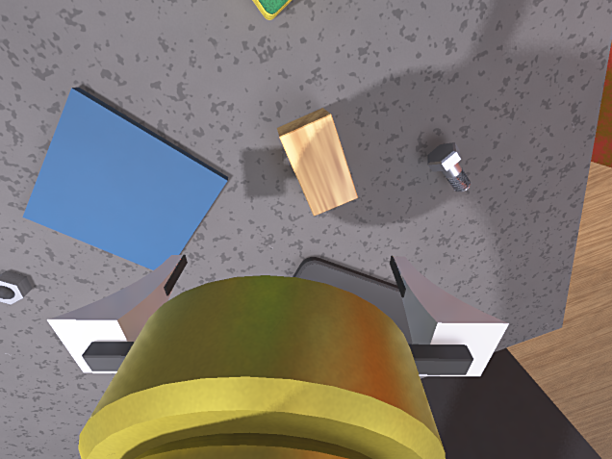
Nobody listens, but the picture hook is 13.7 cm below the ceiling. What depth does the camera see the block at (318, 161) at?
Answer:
approximately 16.9 cm
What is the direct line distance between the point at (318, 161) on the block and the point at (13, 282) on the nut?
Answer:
approximately 22.2 cm
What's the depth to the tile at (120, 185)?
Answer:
approximately 17.7 cm
